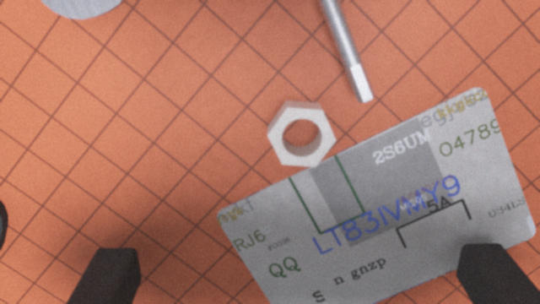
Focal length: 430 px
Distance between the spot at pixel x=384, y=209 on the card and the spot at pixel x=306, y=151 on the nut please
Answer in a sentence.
The 3D distance between the spot at pixel x=384, y=209 on the card and the spot at pixel x=306, y=151 on the nut comes to 1.3 inches.
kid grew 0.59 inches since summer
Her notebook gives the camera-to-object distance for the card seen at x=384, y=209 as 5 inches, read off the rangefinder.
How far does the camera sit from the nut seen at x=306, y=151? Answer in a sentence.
Measured from the camera, the nut seen at x=306, y=151 is 4.6 inches away.
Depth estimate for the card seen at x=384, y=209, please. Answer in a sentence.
In camera coordinates, the card seen at x=384, y=209 has a depth of 5 inches.
